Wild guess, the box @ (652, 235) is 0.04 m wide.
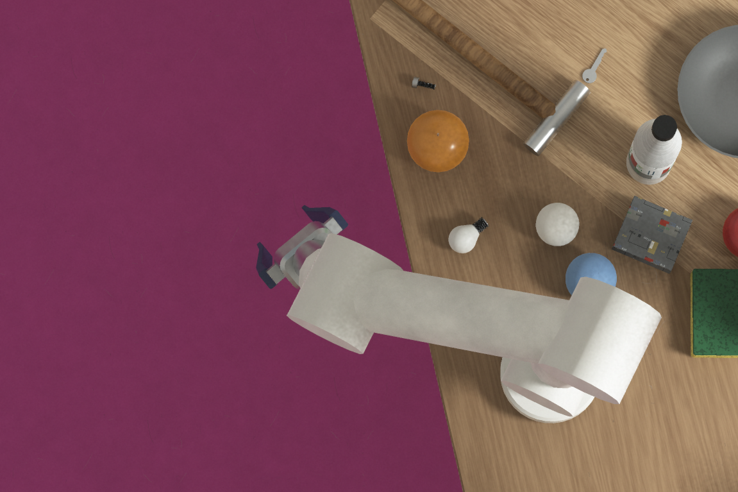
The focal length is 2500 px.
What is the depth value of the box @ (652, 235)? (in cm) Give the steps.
Real size ~ 8.2 cm
Opposite edges: (623, 222), (681, 247)
Apparent size = sqrt((681 - 623)**2 + (247 - 222)**2) = 63 px
Depth = focal length * real size / apparent size = 2500 * 8.2 / 63 = 325.4 cm
